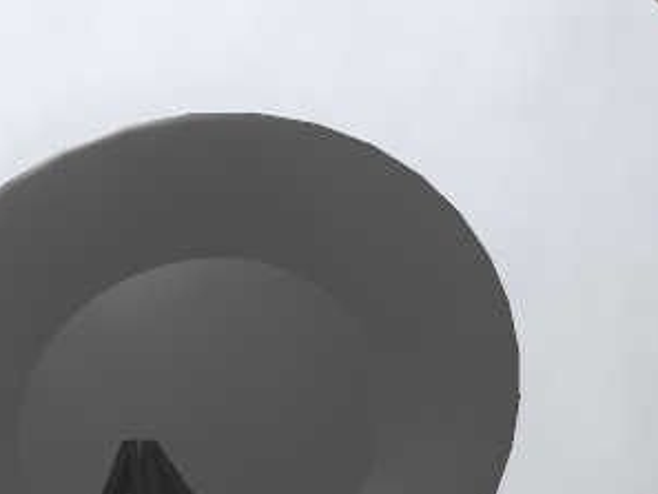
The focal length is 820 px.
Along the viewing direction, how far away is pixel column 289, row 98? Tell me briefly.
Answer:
Around 26.8 cm.
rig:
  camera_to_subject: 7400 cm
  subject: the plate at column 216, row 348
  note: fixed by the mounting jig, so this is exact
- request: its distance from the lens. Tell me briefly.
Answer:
I think there's been a mix-up: it looks like 27.6 cm, not 7400 cm.
